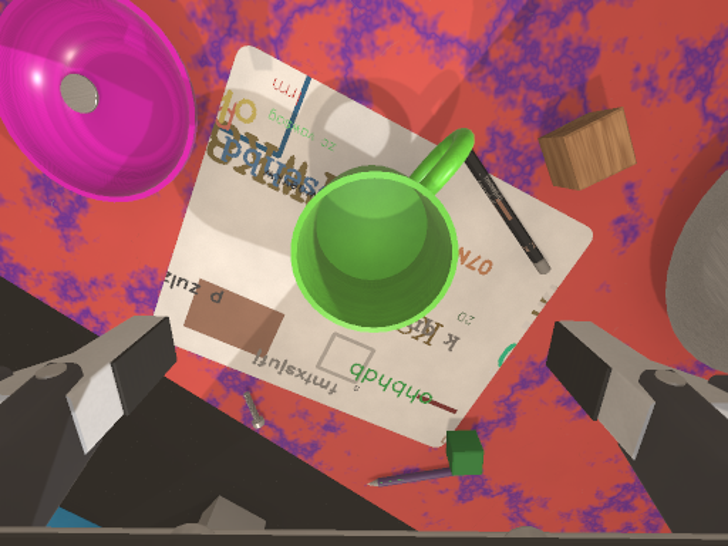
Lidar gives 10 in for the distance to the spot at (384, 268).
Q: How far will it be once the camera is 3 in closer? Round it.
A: That comes to 7 in.
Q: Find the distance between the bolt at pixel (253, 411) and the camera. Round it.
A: 12 in from the camera.
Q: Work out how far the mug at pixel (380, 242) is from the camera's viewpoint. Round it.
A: It's 10 in away.
